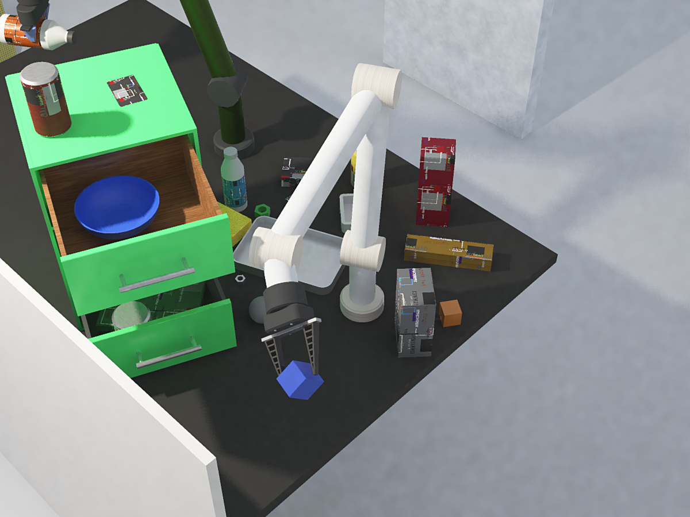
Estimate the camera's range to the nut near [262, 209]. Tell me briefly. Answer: That's 230 cm.
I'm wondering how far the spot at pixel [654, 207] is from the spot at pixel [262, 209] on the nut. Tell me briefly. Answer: About 187 cm.
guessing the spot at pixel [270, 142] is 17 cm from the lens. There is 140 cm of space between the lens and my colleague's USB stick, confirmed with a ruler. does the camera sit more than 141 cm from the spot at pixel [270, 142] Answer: Yep.
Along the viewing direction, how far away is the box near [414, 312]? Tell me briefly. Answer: About 191 cm.
